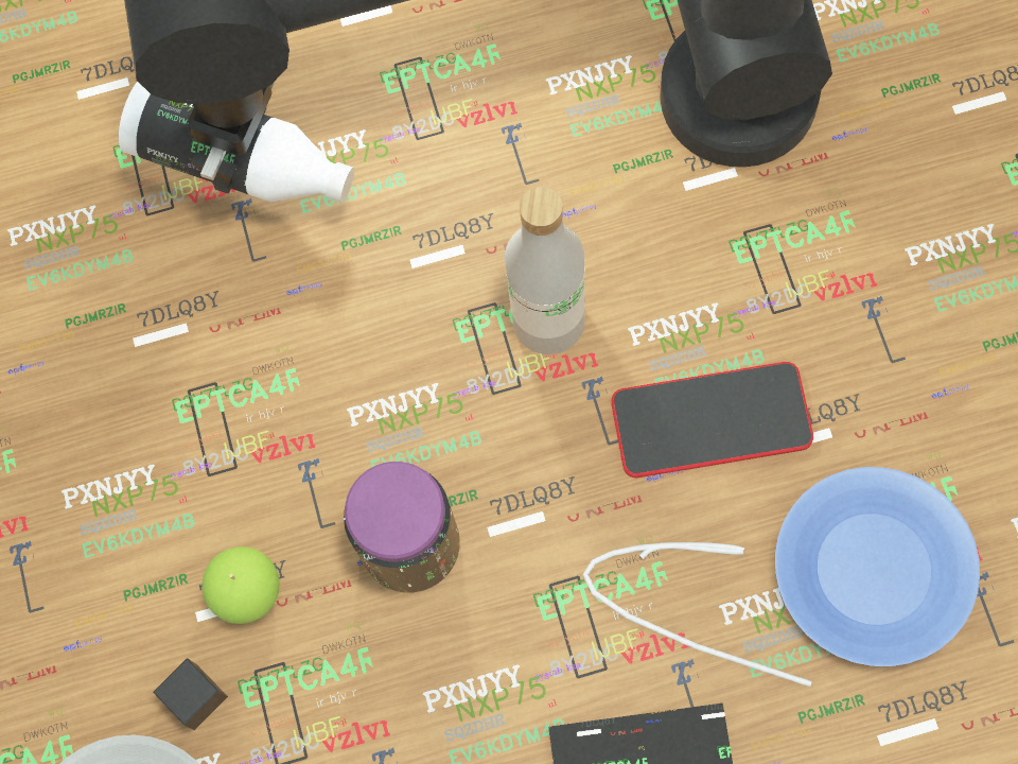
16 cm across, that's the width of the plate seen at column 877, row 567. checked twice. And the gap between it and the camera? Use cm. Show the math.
Actual size = 16.0 cm (as stated)
Edges: (775, 566), (979, 566)
Size in the image = 979 - 775 = 204 px
Focal length ≈ 1690 px
Distance = focal length * actual size / size in the image = 1690 * 16.0 / 204 = 132.5 cm
